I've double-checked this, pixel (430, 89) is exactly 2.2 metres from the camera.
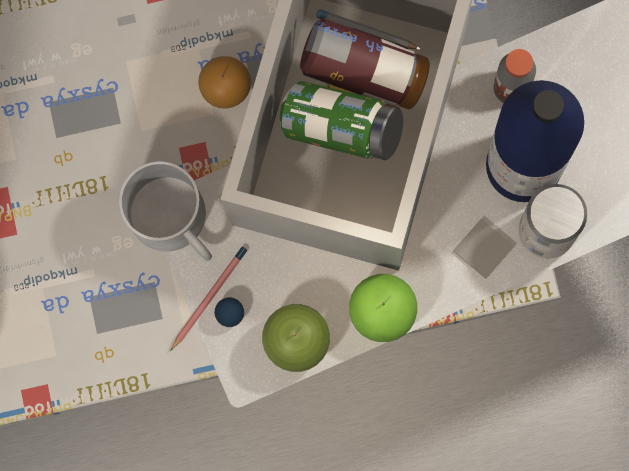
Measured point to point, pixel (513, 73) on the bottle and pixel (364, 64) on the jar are 0.17 metres apart.
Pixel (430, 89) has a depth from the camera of 2.2 metres.
